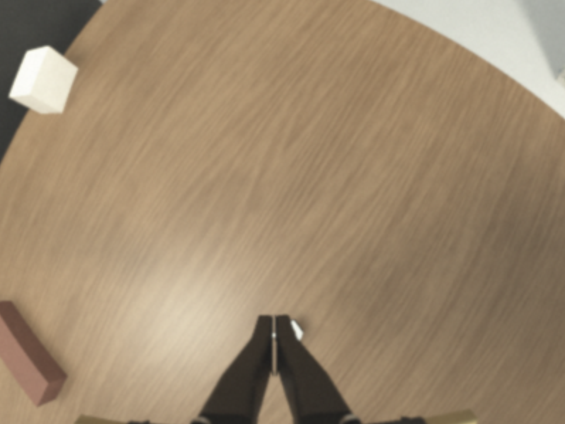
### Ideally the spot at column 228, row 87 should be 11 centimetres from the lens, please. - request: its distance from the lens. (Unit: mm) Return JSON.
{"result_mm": 239}

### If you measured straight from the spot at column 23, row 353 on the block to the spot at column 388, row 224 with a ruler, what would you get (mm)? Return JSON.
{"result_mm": 304}

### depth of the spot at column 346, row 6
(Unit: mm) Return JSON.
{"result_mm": 237}

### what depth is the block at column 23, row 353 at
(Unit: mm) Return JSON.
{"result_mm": 207}

